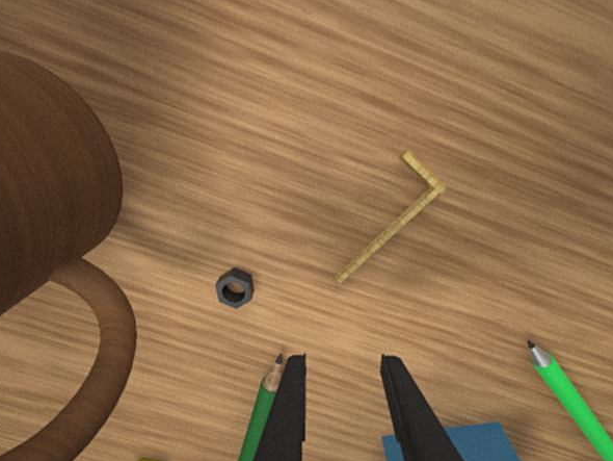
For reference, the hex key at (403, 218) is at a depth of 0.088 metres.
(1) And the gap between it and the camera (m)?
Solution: Depth: 0.088 metres.
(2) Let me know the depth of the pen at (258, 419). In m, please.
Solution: That's 0.112 metres.
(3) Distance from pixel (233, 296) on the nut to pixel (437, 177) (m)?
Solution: 0.065 metres
